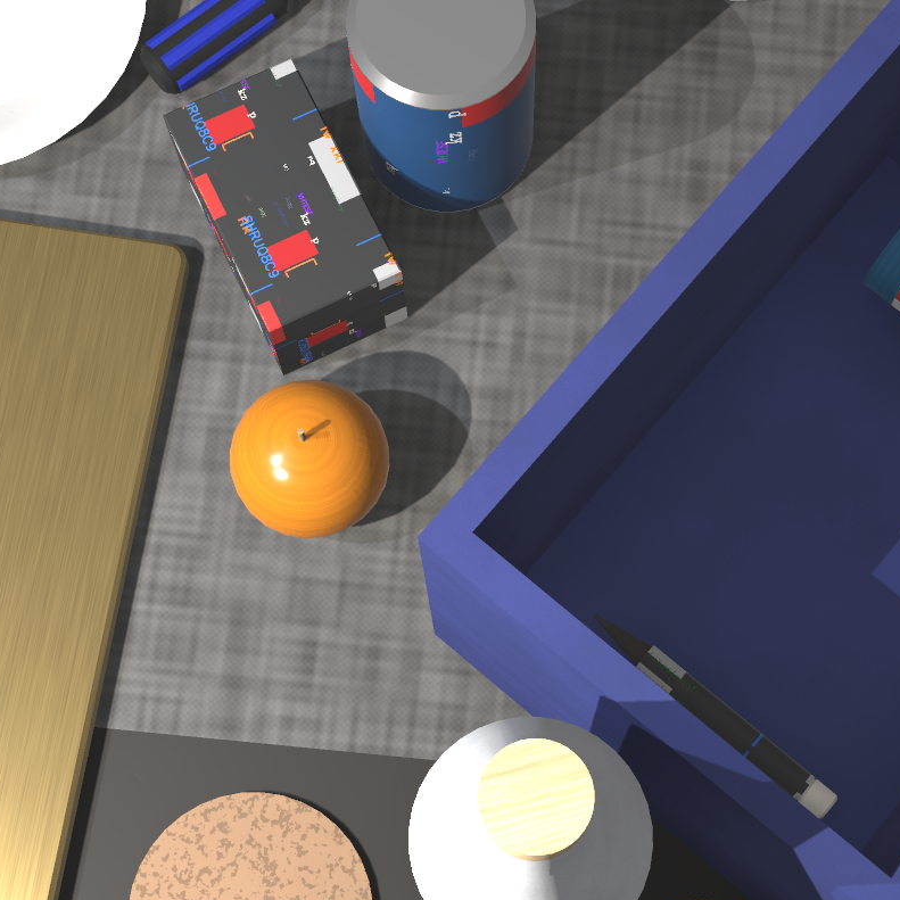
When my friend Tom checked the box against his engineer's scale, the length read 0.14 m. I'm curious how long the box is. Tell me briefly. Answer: The longest visible dimension of the box is 0.14 m.
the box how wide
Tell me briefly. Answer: Width-wise, the box comes in at 0.072 m.
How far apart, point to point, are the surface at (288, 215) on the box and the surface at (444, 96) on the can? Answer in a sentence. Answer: The segment joining the surface at (288, 215) on the box and the surface at (444, 96) on the can has a length of 0.105 m.
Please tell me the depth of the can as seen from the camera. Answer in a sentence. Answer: Seen from the camera, the can lies at a depth of 0.942 m.
